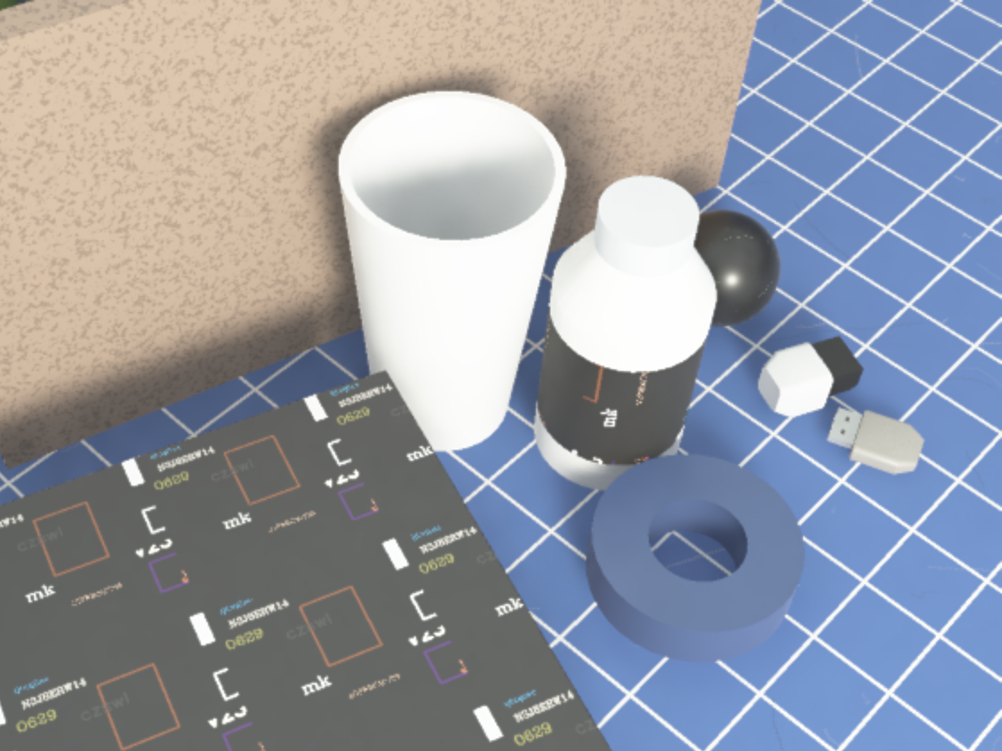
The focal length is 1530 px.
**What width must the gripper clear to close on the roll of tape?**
67 mm

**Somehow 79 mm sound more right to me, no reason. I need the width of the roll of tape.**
67 mm

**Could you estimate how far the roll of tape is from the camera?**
478 mm

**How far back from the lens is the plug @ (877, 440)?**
534 mm

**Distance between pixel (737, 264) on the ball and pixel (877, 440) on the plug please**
78 mm

